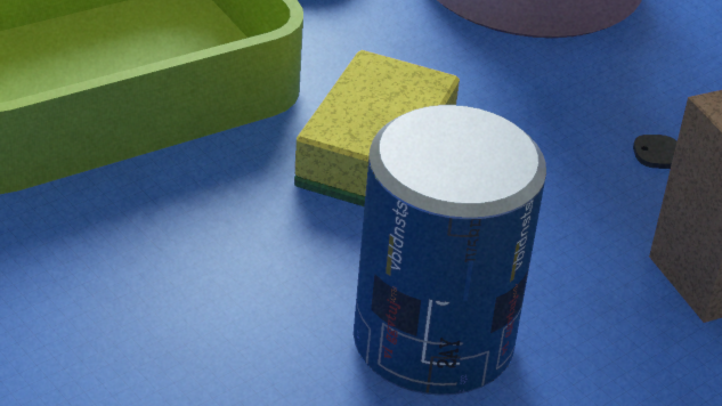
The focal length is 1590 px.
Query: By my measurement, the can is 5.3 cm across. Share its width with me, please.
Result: 5.3 cm
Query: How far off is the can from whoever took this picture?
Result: 47.8 cm
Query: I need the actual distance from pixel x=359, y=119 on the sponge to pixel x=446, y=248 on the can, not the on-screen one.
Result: 13 cm
